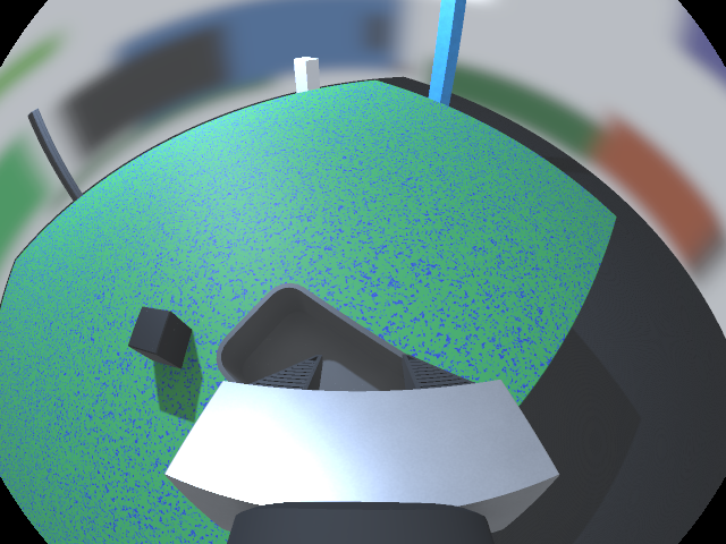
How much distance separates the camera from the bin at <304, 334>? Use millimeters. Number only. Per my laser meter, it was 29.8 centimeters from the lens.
298

